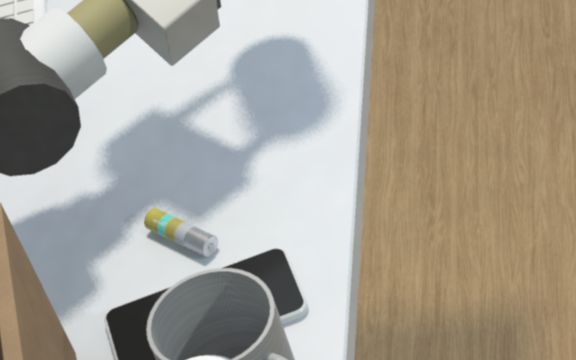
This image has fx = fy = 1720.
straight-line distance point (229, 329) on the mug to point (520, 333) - 1.233 m
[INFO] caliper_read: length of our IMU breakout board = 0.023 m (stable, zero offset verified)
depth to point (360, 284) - 2.544 m
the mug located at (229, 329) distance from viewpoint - 1.243 m
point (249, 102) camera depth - 1.462 m
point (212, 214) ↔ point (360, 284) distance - 1.186 m
